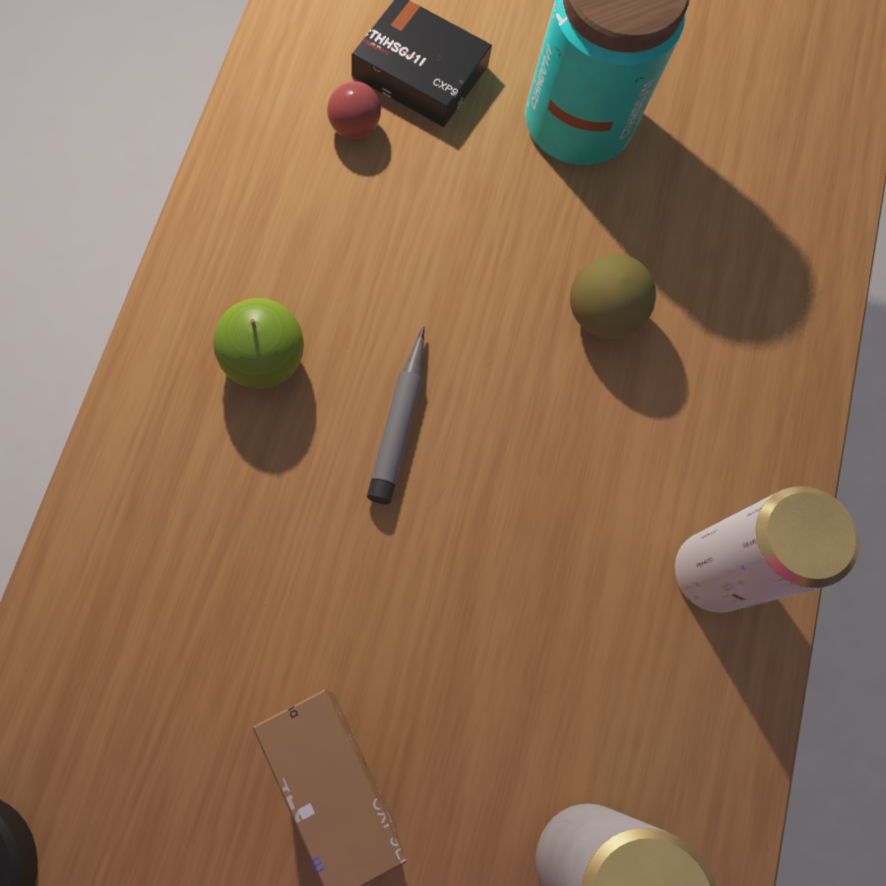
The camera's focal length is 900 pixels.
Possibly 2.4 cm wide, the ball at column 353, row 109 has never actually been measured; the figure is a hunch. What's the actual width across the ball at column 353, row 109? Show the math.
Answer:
Distance ≈ 64.9 cm
Edges: (327, 109), (380, 109)
Apparent size = 380 − 327 = 53 px
Physical size = distance × apparent size ÷ focal length = 64.9 × 53 ÷ 900 = 3.8 cm
